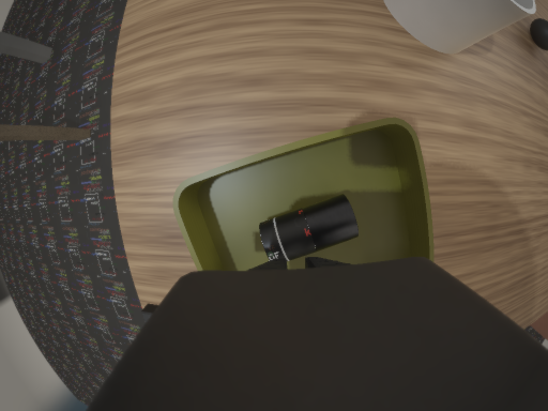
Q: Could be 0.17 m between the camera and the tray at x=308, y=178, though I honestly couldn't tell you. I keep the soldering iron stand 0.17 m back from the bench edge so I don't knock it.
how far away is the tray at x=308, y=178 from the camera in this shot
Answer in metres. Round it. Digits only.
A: 0.13
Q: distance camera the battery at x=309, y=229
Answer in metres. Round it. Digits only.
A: 0.11
